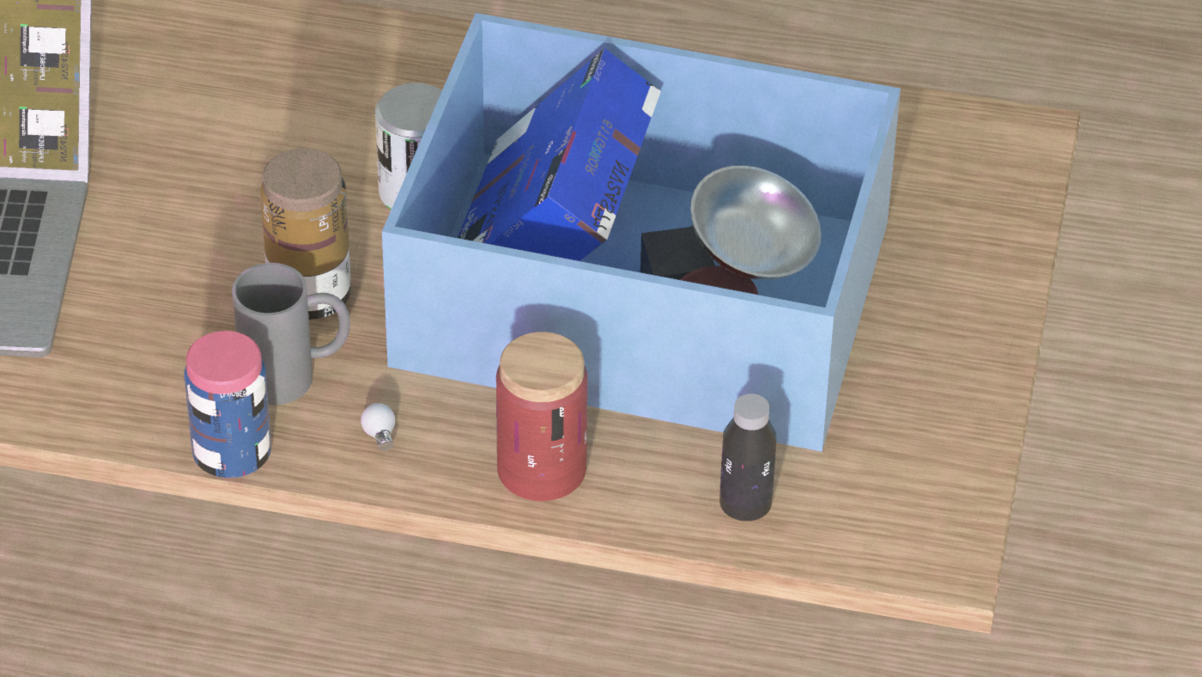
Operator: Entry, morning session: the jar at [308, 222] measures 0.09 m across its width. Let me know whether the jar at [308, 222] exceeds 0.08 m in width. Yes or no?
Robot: Yes
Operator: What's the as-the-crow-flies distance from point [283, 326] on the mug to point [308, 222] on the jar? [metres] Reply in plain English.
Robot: I get 0.13 m.
